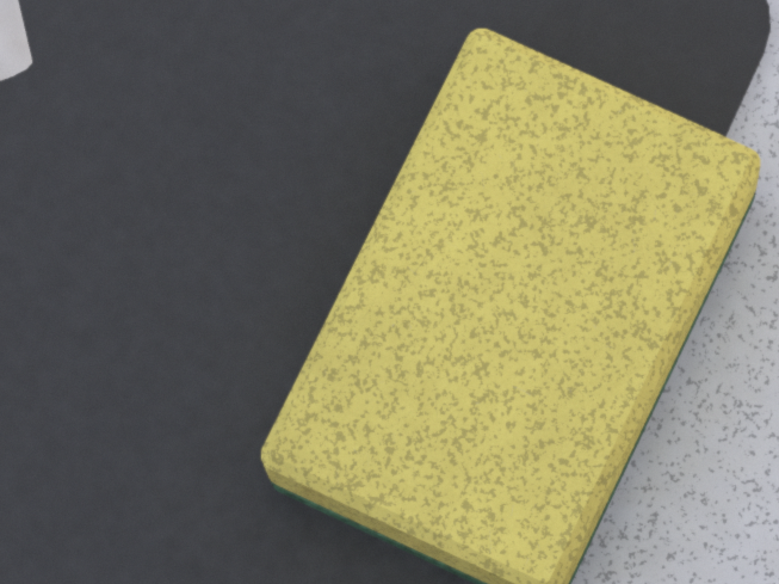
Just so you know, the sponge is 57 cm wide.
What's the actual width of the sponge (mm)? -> That 57 cm doesn't fit this picture. I'd estimate 57 mm.
